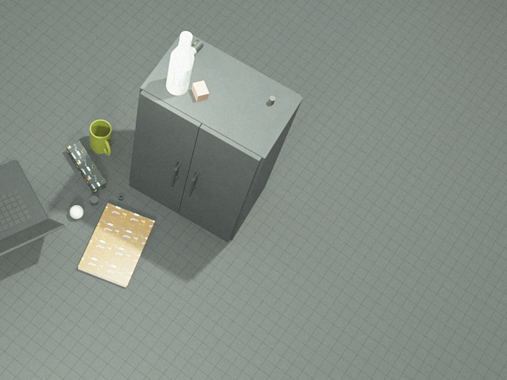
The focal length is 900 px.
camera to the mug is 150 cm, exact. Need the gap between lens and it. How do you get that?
Distance = 150.0 cm (from the question)
Answer: 150.0 cm
